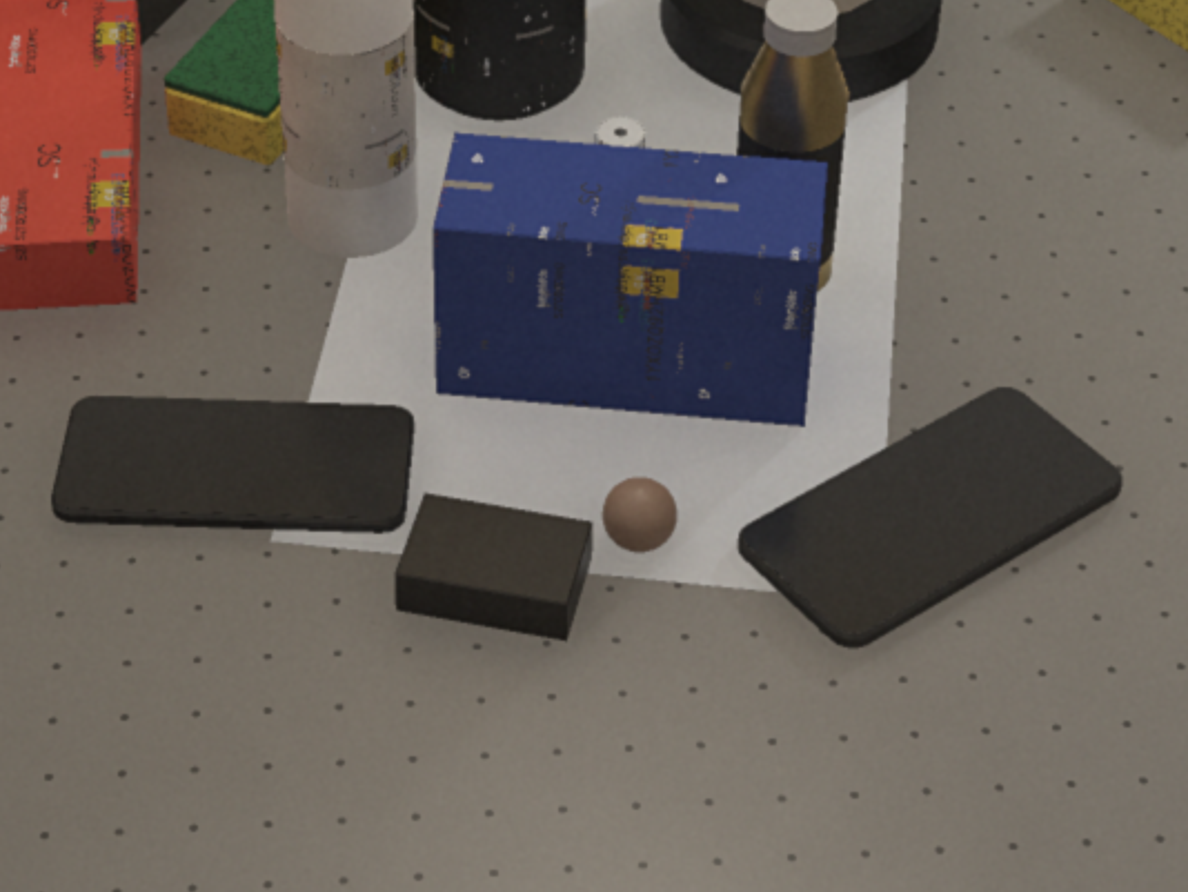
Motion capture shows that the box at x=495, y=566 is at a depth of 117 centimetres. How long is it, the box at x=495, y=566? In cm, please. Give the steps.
Distance ≈ 117.0 cm (your figure)
Edges: (404, 549), (583, 582)
Apparent size = √((583 - 404)² + (582 - 549)²) = 182 px
Focal length ≈ 2950 px
Real size = distance · apparent size / focal length = 117.0 · 182 / 2950 = 7.2 cm
